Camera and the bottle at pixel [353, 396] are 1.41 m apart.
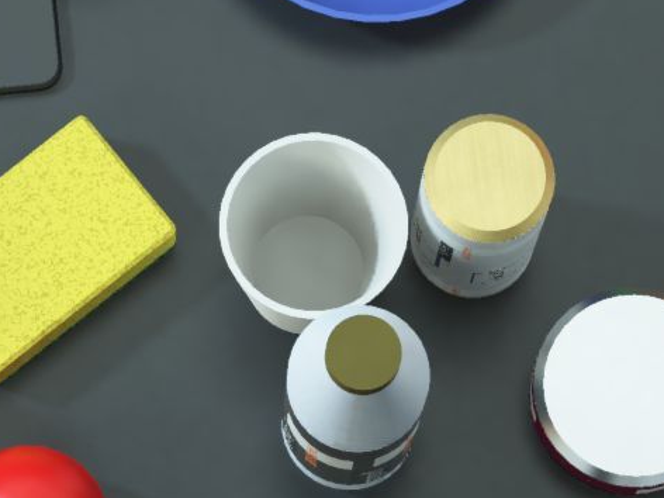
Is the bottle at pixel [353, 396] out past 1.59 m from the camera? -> nope
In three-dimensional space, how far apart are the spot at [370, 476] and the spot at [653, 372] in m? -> 0.09
